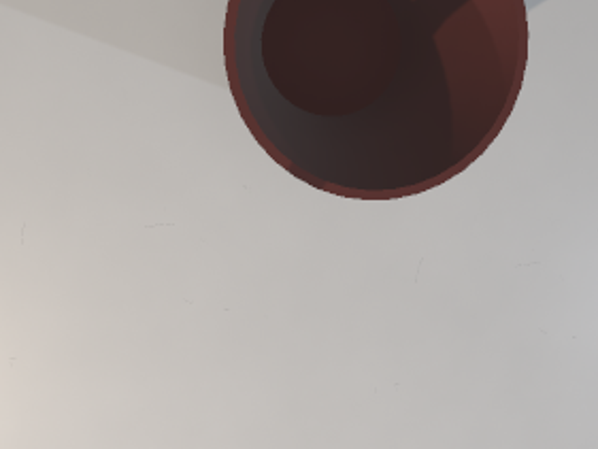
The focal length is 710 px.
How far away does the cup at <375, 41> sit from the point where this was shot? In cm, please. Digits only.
27.9
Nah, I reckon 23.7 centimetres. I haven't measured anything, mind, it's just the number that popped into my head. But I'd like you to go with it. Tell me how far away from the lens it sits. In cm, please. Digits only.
27.9
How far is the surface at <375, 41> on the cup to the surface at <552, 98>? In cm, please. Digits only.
8.3
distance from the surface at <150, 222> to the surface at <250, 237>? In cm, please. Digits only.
4
